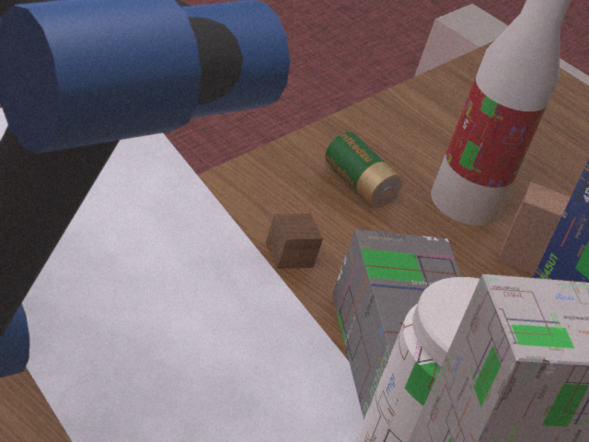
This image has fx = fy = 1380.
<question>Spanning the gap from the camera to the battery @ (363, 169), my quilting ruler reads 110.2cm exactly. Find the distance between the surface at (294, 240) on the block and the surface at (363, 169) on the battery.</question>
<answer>12.2cm</answer>
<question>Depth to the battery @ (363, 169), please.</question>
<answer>Based on your figure, 110.2cm.</answer>
